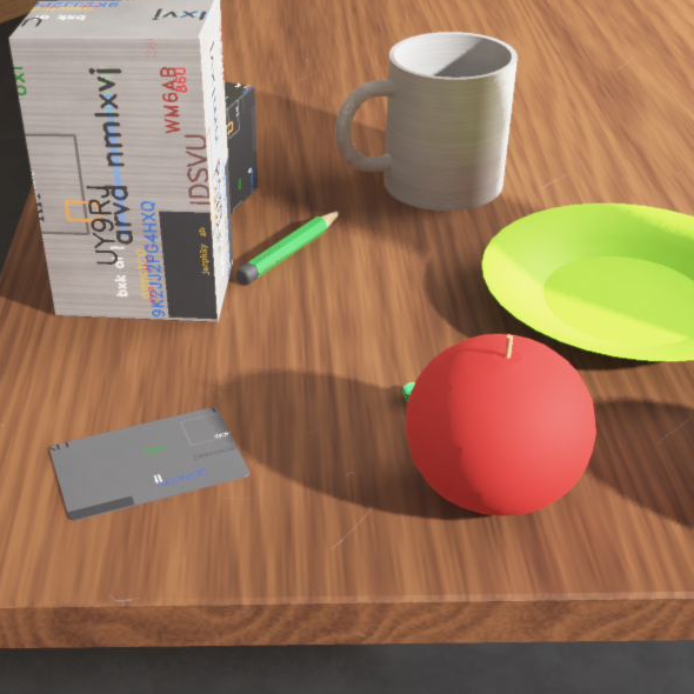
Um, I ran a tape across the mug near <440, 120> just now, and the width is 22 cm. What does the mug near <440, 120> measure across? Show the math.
Actual span ≈ 22.0 cm (from the question)
Answer: 22.0 cm
